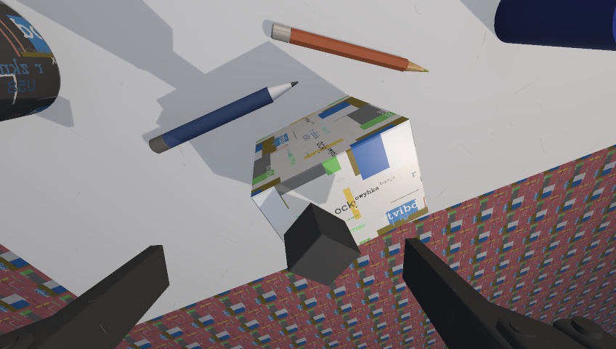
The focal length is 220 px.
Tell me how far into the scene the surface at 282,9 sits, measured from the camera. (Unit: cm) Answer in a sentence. The distance from the camera to the surface at 282,9 is 15.8 centimeters.
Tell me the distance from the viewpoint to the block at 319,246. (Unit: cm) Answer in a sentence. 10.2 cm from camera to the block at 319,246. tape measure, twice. The block at 319,246 has a depth from the camera of 10.2 centimeters.
